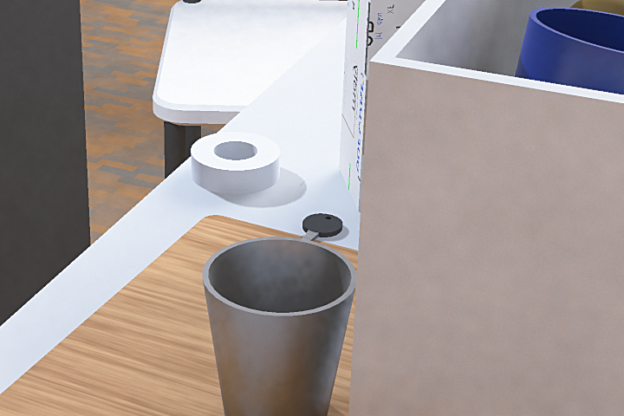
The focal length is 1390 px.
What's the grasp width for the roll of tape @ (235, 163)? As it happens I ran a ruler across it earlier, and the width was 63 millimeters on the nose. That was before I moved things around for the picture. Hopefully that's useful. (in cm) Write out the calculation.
Physical size = 6.3 cm (from the question)
No estimate is needed, so the answer is 6.3 cm.
